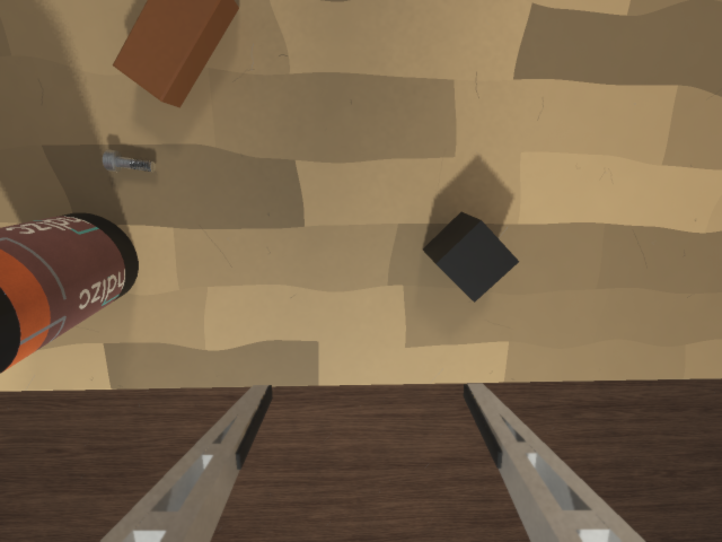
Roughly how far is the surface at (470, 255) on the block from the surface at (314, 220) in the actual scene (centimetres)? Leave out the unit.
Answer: 9.5
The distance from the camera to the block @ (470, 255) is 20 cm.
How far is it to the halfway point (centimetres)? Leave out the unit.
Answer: 10
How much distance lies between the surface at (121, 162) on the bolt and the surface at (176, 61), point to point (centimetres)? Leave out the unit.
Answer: 6.4
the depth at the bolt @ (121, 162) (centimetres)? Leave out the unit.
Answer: 19.8
